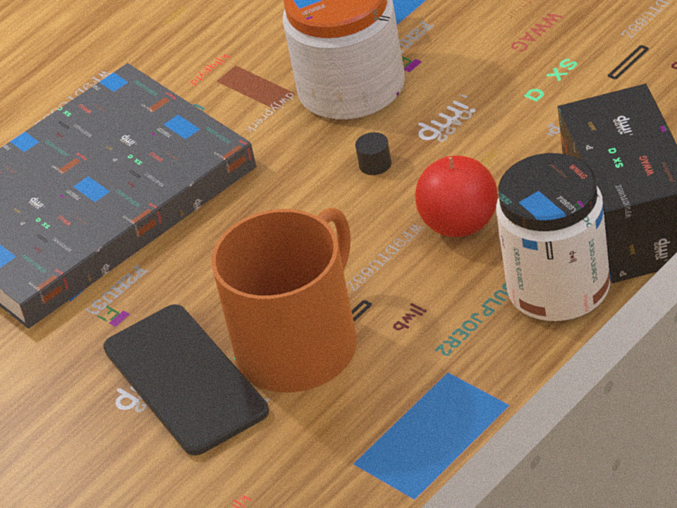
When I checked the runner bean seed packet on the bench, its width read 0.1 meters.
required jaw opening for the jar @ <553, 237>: 0.07 meters
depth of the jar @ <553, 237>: 1.7 meters
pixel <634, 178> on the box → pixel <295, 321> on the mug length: 0.27 meters
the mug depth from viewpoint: 1.71 meters
